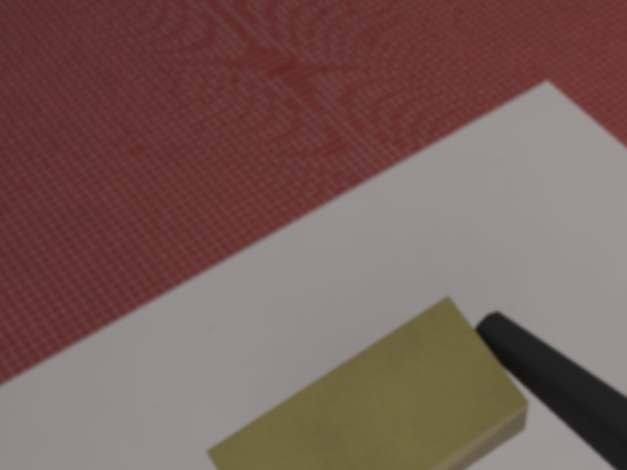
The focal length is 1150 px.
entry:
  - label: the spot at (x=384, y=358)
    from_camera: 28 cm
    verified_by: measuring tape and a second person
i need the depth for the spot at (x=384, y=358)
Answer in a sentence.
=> The distance from the camera to the spot at (x=384, y=358) is 28 cm.
